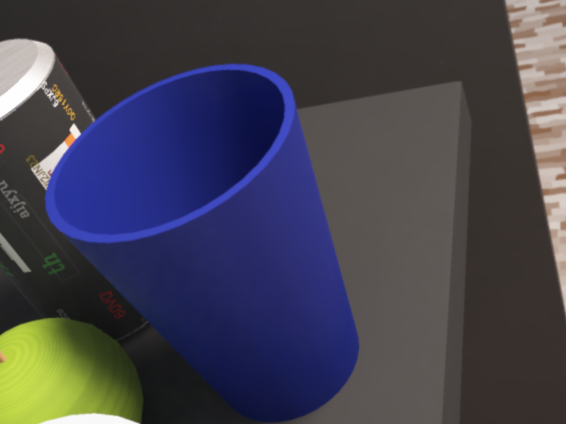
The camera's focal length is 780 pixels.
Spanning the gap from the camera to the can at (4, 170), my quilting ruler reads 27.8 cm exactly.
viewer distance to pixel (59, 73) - 29.1 cm.
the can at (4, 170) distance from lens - 27.8 cm.
